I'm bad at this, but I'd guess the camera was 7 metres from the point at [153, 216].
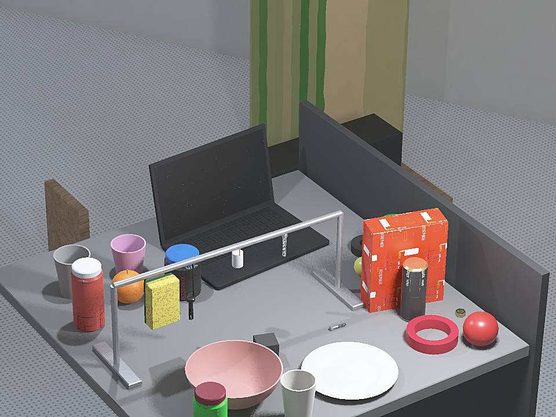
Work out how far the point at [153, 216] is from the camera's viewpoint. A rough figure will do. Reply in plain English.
The point at [153, 216] sits about 6.1 metres away.
